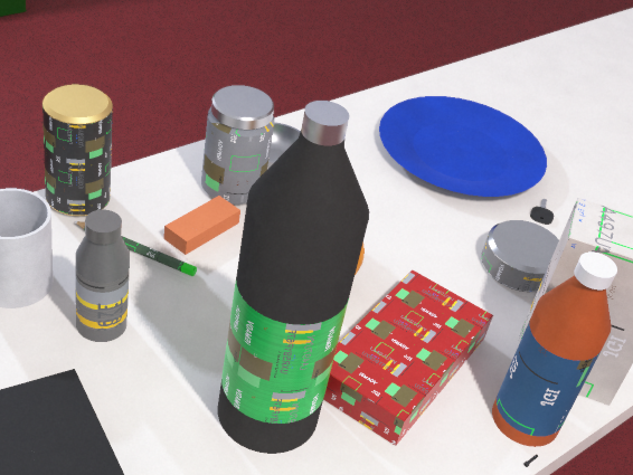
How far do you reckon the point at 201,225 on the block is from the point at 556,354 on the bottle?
0.387 m
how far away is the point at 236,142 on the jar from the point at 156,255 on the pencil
0.143 m
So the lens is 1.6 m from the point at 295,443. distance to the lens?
1.6 m
